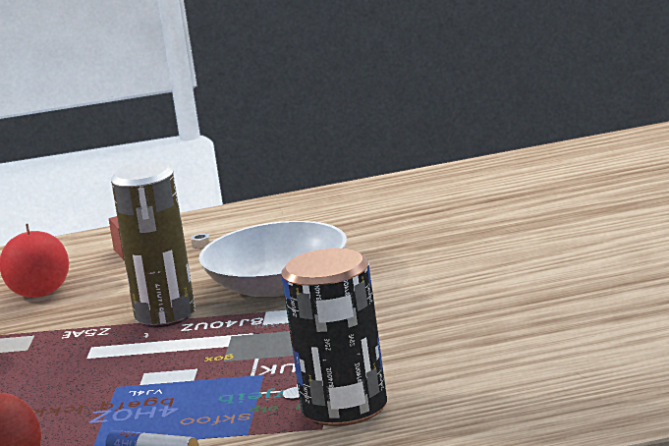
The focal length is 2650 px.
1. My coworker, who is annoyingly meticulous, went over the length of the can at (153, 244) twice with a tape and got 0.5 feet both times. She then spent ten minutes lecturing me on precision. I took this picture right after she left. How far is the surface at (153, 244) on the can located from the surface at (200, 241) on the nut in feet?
0.7 feet
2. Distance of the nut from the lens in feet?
8.6 feet
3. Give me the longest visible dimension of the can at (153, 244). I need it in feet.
0.5 feet
